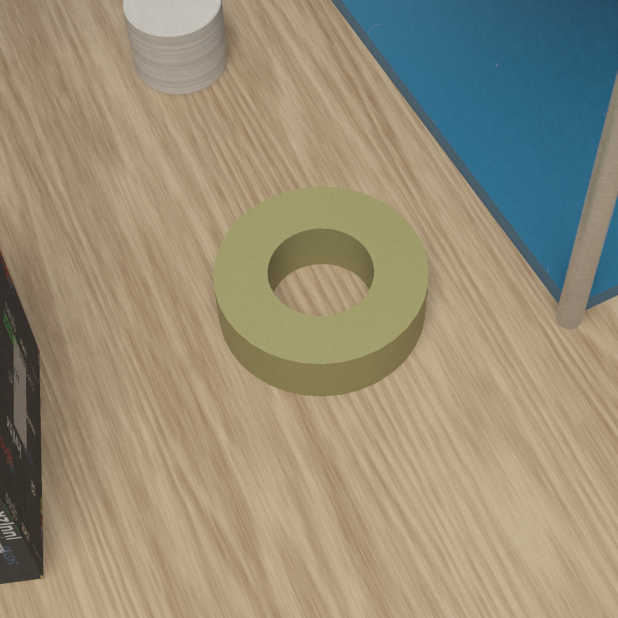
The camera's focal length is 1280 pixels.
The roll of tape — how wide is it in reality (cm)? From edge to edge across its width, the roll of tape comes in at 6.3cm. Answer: 6.3
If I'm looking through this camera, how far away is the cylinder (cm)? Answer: 42.7
